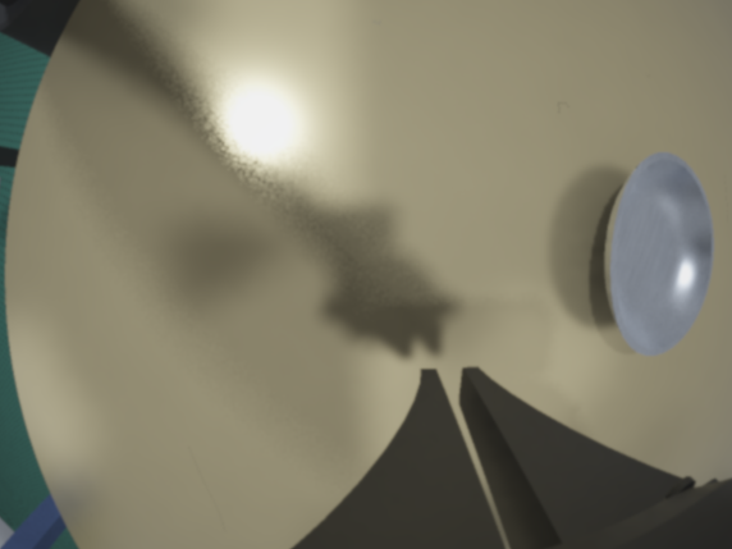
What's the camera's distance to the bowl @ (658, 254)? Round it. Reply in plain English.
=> The camera sees the bowl @ (658, 254) at a depth of 4in.
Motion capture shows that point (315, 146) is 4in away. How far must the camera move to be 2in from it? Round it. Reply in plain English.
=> That would be 2in.
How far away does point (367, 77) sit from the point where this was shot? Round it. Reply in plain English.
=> In camera coordinates, point (367, 77) has a depth of 4in.
